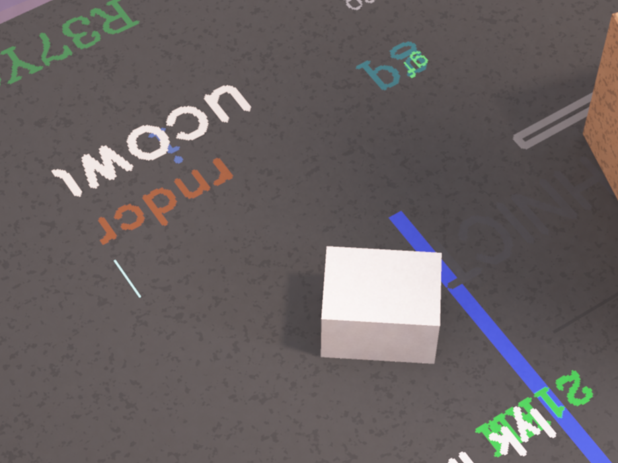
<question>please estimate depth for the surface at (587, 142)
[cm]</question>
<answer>~58 centimetres</answer>
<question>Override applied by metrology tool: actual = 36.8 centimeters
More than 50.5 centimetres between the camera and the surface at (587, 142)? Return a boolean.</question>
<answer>false</answer>
